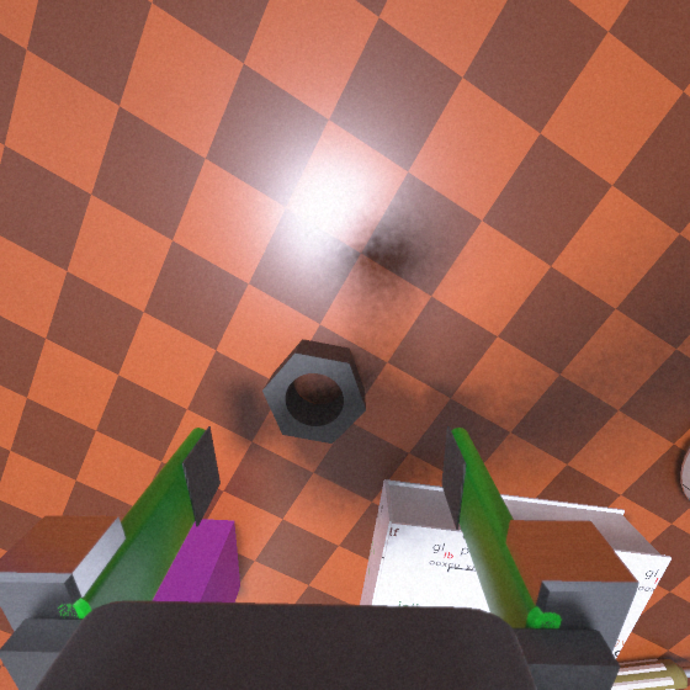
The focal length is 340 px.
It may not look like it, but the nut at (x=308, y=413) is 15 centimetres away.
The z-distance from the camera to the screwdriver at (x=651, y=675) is 19.7 centimetres.
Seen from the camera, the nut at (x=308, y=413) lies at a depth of 15 centimetres.
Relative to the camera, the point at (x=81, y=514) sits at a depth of 18.4 centimetres.
